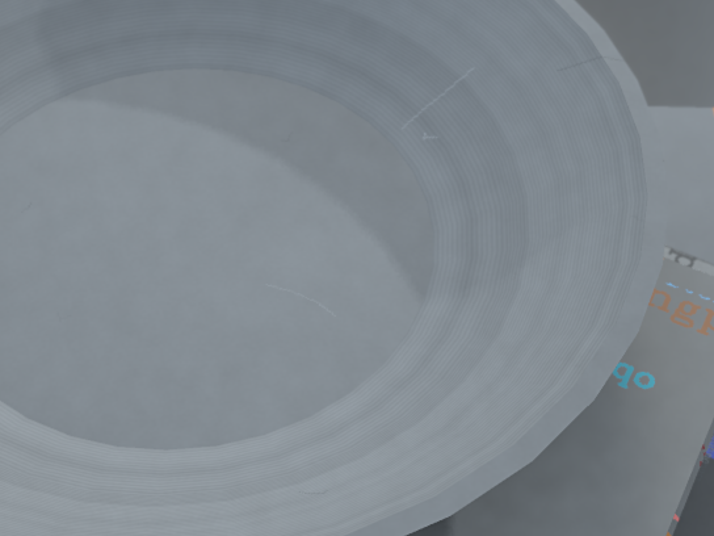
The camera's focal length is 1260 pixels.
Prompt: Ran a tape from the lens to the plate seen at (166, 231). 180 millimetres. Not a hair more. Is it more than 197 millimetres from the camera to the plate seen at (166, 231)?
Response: No

